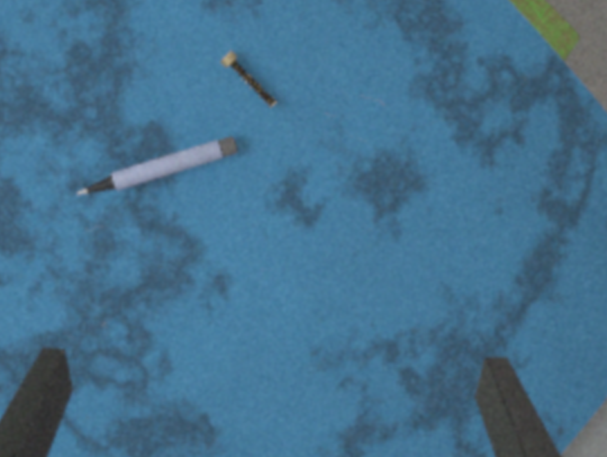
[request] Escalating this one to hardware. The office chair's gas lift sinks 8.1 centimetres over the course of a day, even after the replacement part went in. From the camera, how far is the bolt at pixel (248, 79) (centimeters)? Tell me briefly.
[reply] Depth: 35.9 cm.
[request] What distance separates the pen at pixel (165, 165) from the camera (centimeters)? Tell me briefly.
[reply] Around 35.4 cm.
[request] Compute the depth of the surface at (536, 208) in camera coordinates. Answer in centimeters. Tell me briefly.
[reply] Maybe 41.4 cm.
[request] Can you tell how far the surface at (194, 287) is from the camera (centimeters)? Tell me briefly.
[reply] The surface at (194, 287) sits about 37.9 cm away.
